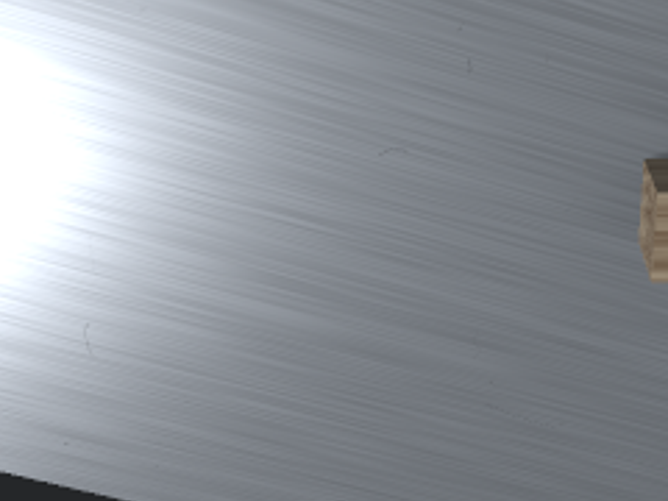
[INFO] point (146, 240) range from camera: 246 millimeters
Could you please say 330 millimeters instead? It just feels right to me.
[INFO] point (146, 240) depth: 246 millimeters
